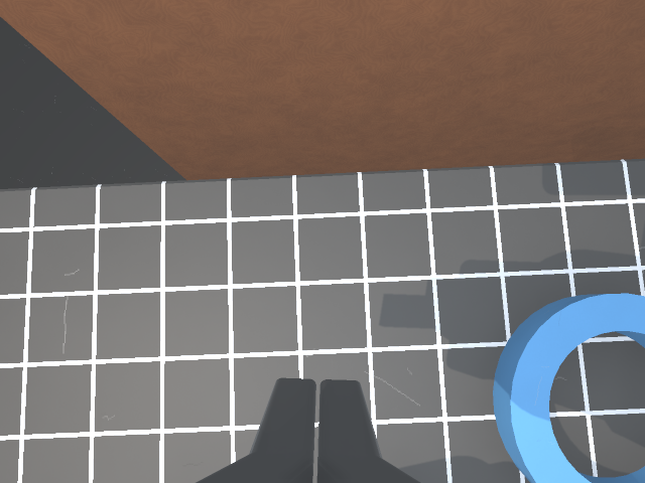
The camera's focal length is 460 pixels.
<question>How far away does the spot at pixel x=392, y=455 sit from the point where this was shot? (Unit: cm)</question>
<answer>About 24 cm.</answer>
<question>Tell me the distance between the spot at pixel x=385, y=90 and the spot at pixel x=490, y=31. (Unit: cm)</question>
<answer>Roughly 15 cm.</answer>
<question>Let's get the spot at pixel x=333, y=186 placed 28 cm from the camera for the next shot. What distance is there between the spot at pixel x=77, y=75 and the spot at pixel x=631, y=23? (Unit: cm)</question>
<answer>The distance is about 61 cm.</answer>
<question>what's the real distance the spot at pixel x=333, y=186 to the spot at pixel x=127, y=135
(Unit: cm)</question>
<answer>Straight line: 92 cm.</answer>
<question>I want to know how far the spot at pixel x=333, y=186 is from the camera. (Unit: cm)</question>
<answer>About 26 cm from the camera.</answer>
